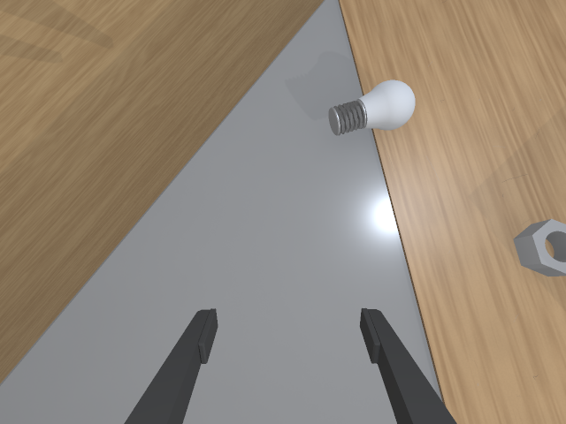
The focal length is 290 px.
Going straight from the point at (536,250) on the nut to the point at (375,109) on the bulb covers 4.4 inches.
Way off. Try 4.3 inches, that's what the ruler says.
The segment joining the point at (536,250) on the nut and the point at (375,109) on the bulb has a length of 4.3 inches.
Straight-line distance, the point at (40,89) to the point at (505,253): 16 inches.
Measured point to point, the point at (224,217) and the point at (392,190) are 3.9 inches apart.
